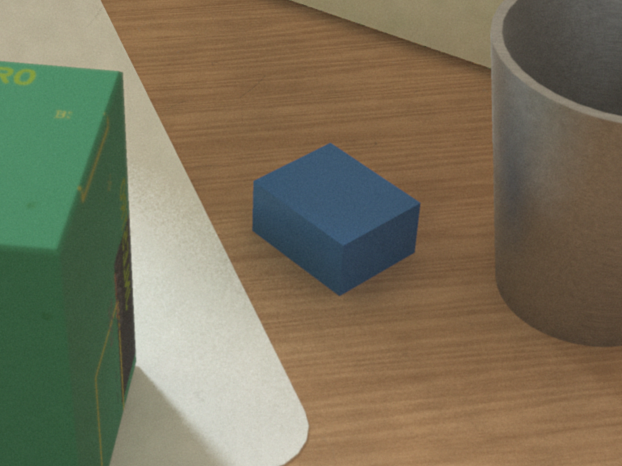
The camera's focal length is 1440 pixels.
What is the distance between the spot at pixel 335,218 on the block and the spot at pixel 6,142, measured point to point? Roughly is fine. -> About 13 centimeters.
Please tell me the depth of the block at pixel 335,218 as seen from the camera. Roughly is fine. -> That's 43 centimeters.
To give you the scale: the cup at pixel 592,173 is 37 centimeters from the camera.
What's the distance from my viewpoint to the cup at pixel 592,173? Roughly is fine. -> 37 centimeters.
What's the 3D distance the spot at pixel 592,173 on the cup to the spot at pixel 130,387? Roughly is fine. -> Straight line: 14 centimeters.
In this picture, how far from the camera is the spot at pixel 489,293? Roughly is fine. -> That's 43 centimeters.
